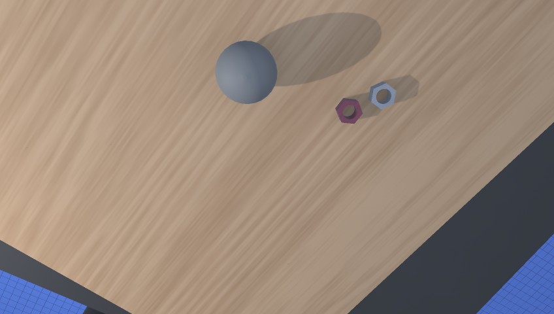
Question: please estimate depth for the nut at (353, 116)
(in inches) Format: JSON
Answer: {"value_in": 10.7}

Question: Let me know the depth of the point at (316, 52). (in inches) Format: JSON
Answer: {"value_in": 10.3}

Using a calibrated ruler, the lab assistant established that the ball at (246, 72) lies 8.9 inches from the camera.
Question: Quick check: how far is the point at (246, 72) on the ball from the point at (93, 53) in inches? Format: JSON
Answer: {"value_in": 4.5}

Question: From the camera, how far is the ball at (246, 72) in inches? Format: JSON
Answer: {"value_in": 8.9}

